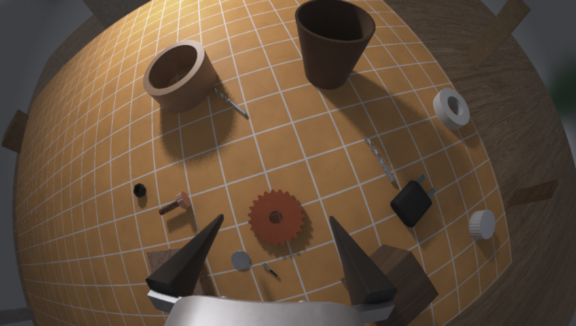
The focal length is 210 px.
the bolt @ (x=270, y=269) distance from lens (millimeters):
194
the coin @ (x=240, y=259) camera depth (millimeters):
199
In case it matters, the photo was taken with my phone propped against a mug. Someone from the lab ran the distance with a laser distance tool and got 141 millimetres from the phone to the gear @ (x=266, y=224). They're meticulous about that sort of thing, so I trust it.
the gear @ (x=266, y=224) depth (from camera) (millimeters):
141
